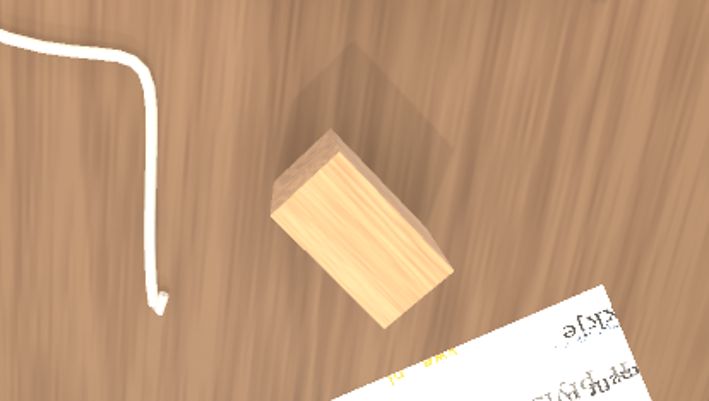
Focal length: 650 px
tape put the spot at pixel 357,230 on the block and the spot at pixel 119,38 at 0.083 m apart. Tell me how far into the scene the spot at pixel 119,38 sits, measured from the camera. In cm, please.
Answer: The depth is 16.7 cm.
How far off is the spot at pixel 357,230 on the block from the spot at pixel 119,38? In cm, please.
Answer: I get 8.3 cm.
